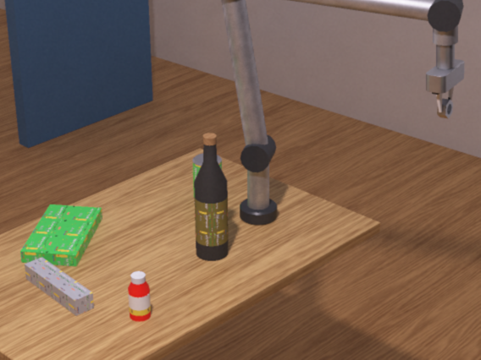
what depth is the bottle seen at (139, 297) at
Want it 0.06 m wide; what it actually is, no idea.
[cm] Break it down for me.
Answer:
Physical span ≈ 4.2 cm
Edge pixels: (129, 297), (149, 296)
Span in the image = √((149 - 129)² + (297 - 296)²) = 20 px
Focal length ≈ 1120 px
Depth = focal length · physical span / span in the image = 1120 · 4.2 / 20 = 235.2 cm
